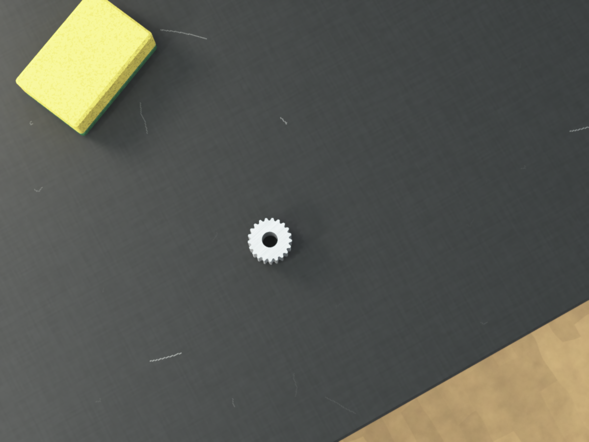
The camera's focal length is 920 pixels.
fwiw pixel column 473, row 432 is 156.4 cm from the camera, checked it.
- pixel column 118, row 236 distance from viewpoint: 66.7 cm
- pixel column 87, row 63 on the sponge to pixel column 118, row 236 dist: 12.6 cm
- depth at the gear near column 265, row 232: 64.8 cm
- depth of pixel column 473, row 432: 156.4 cm
